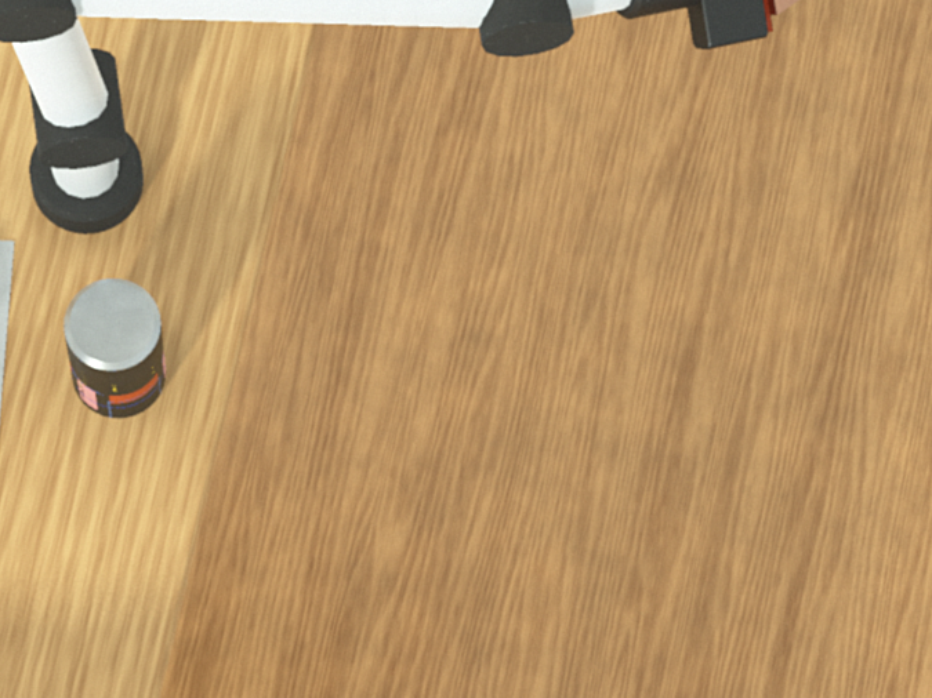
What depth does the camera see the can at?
around 3.62m
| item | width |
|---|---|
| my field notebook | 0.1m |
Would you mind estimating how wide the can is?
around 0.06m
